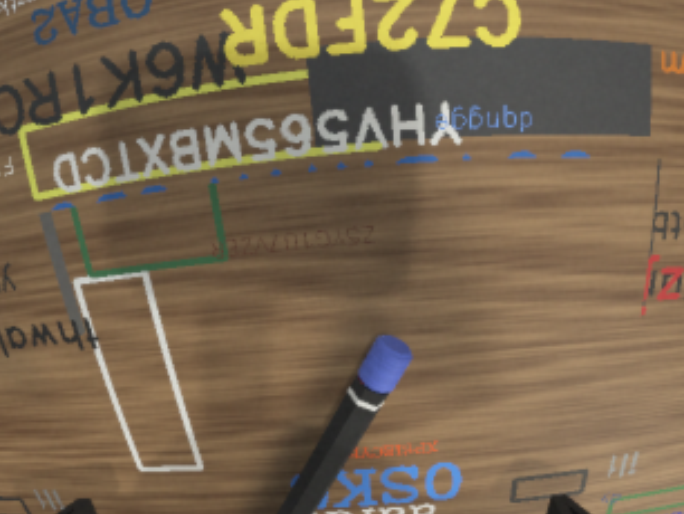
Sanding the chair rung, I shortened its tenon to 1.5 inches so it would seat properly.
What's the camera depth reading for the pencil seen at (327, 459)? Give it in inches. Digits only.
5
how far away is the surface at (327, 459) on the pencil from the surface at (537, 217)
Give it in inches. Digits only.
2.9
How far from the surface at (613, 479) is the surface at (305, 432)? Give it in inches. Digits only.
3.6
